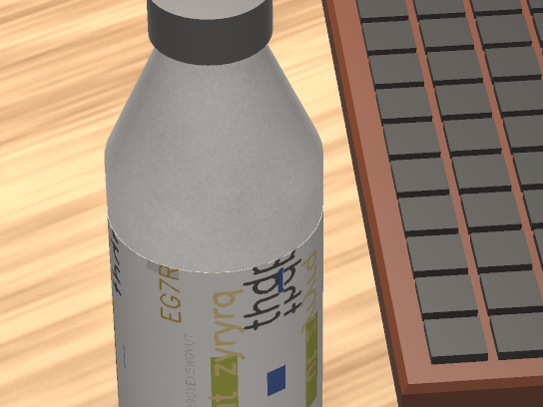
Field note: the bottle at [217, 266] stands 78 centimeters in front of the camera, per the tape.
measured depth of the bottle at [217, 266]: 78 centimeters.
